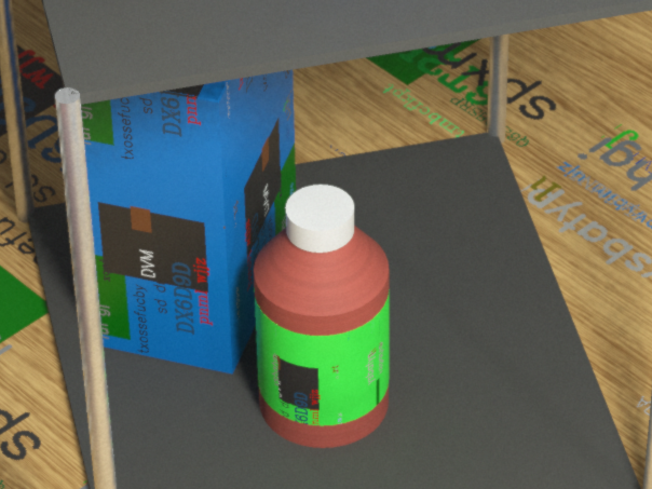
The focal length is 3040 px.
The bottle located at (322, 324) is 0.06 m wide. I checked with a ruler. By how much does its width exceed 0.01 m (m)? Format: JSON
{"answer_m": 0.05}
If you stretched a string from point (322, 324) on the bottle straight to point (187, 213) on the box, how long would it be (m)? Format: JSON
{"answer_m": 0.08}
